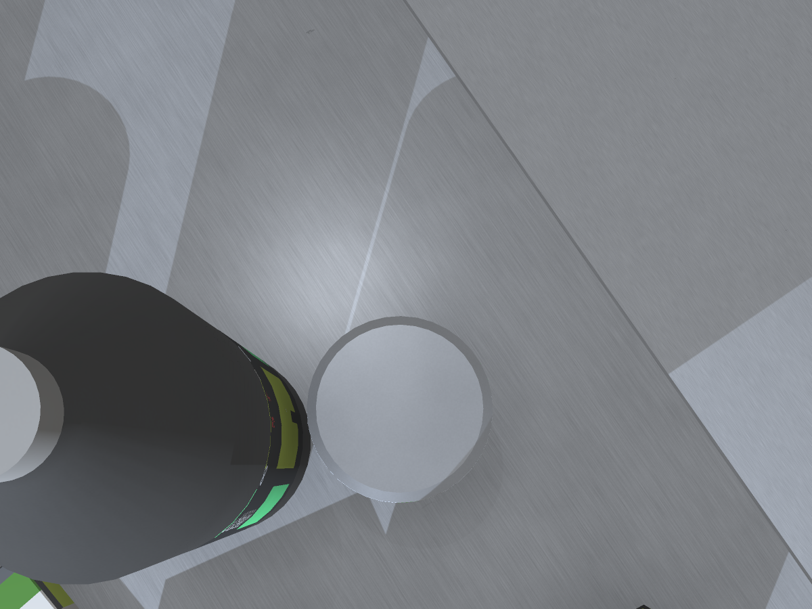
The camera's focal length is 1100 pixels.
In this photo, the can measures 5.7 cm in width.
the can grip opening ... 5.7 cm
